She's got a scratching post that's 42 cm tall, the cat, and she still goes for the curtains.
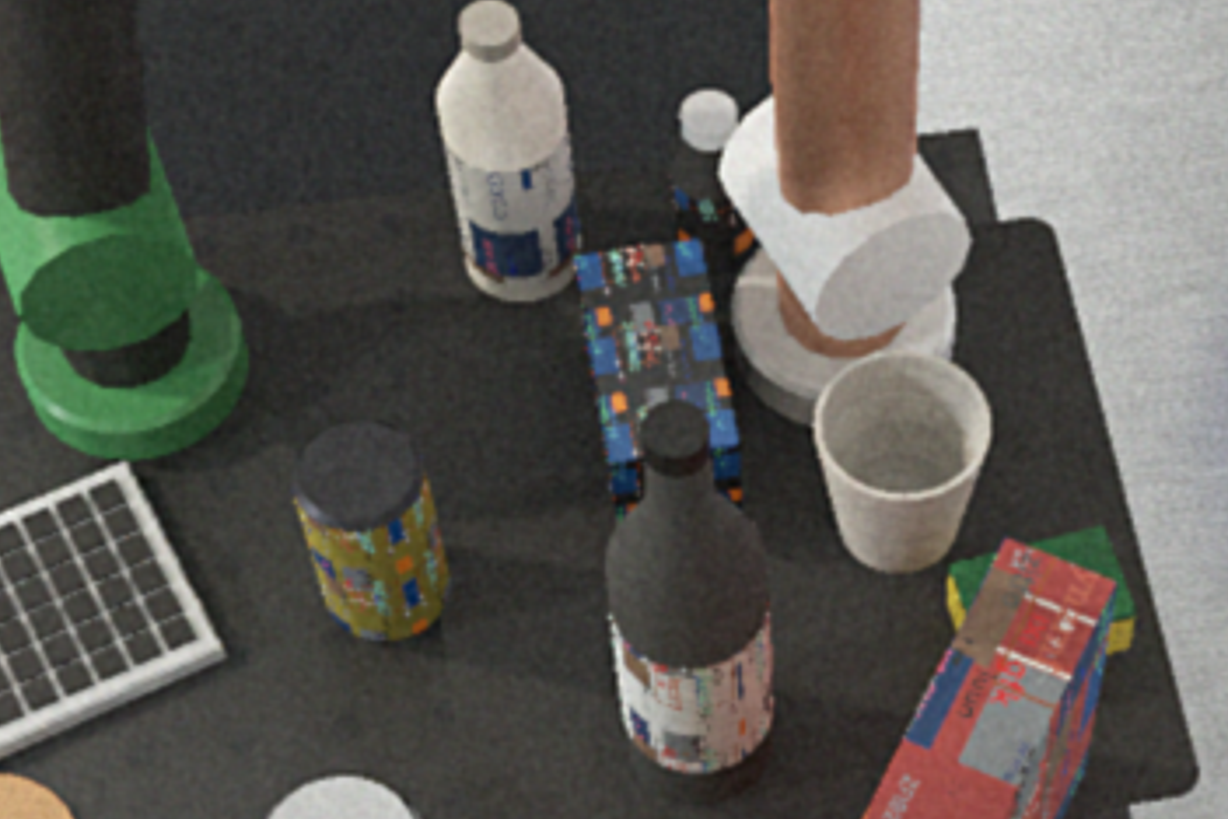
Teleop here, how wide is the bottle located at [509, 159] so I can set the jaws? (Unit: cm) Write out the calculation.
Distance from the camera ~ 157.5 cm
Opposite edges: (449, 159), (567, 142)
Span in the image = sqrt((567 - 449)**2 + (159 - 142)**2) = 119 px
Focal length ~ 2980 px
Physical span = distance from the camera * span in the image / focal length = 157.5 * 119 / 2980 = 6.3 cm
